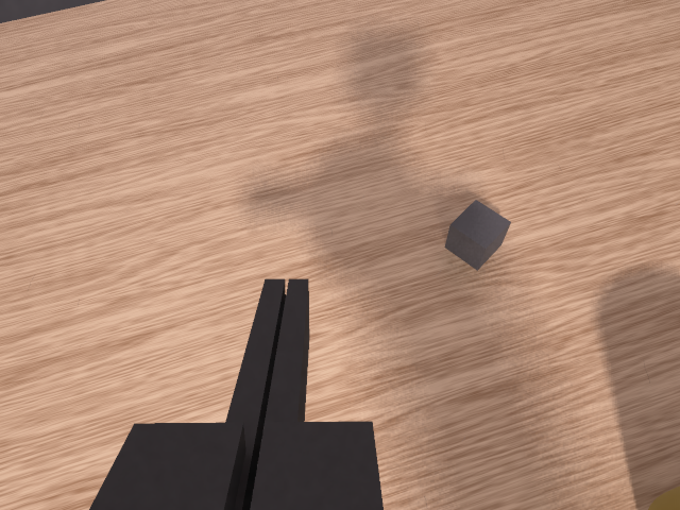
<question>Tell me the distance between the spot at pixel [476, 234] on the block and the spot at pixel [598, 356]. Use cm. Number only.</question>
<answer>9.2</answer>
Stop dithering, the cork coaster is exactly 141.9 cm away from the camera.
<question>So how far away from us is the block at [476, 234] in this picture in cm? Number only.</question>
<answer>26.9</answer>
